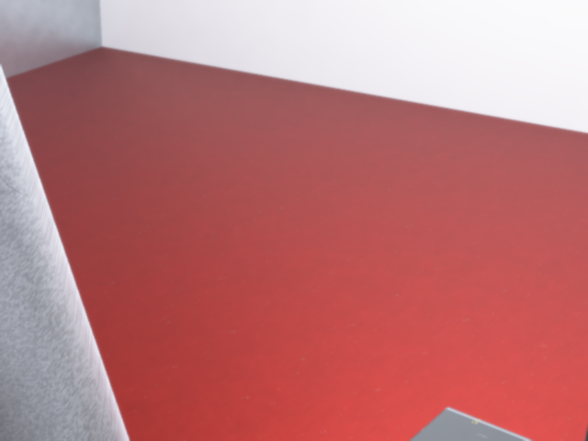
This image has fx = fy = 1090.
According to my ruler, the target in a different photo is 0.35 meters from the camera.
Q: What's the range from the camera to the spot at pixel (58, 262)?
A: I'd say 0.286 meters.
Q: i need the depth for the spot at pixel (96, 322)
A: 2.325 meters, roughly.
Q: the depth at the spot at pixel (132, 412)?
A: Roughly 2.017 meters.
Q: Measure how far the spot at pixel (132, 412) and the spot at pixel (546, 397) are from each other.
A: Looks like 0.79 meters.
